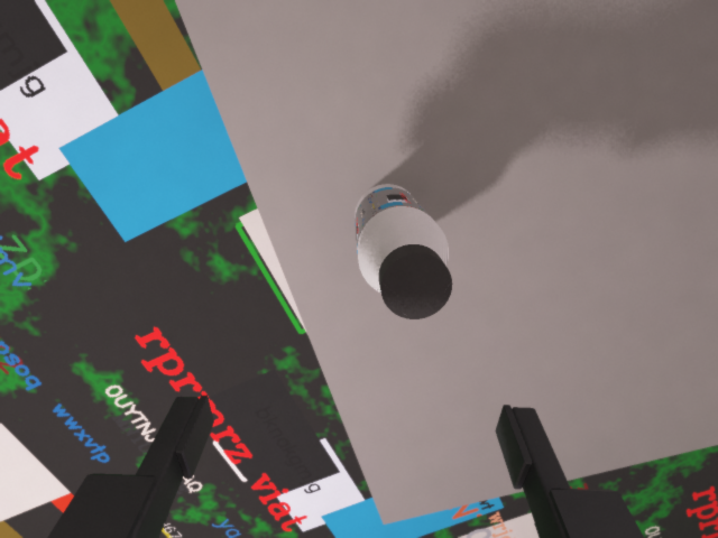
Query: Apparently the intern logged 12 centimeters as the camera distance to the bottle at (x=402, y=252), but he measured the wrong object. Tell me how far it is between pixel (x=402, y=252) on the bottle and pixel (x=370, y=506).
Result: 33.3 centimeters.
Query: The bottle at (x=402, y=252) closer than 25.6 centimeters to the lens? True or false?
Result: True.
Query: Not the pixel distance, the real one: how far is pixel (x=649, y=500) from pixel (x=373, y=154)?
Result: 44.4 centimeters.
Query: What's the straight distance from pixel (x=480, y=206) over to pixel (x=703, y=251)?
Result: 18.2 centimeters.
